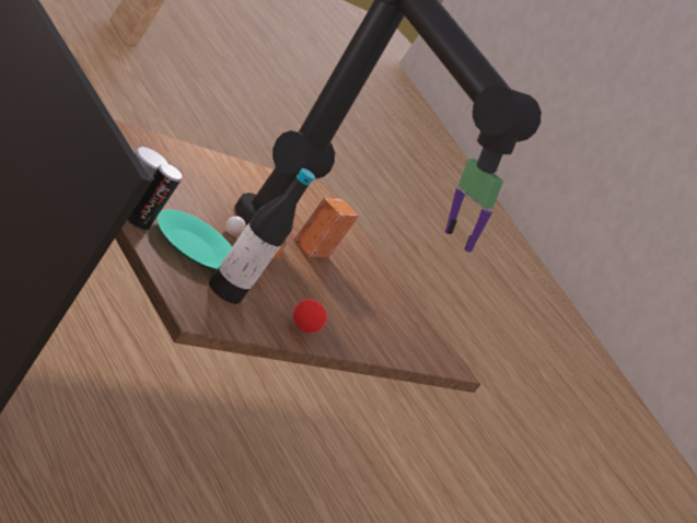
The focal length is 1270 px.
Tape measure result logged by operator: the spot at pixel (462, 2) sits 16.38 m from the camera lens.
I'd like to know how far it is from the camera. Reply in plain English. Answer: That's given as 16.38 m.
